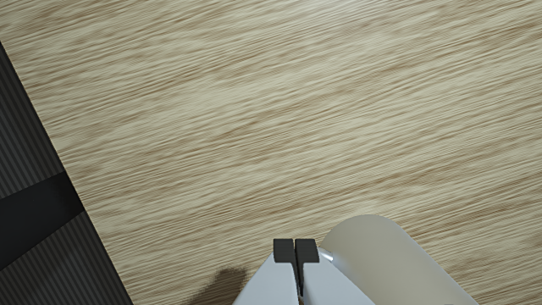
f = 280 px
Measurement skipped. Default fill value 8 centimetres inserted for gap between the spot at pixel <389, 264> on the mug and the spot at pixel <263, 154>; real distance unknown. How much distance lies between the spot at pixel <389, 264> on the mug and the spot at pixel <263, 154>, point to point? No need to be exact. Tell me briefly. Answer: Just about 11 centimetres.
